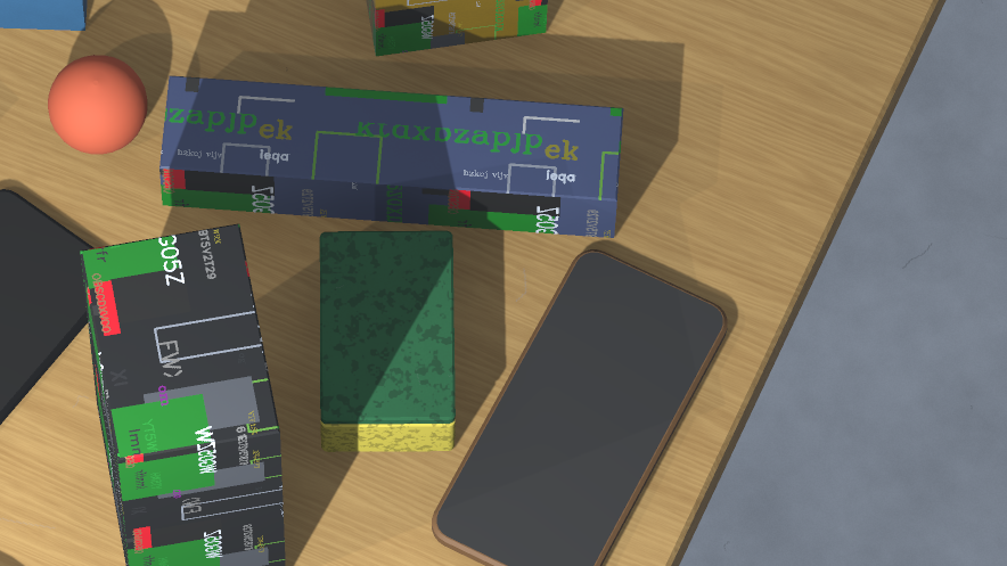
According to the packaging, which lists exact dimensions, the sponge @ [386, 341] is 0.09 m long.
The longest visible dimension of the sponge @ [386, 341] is 0.09 m.
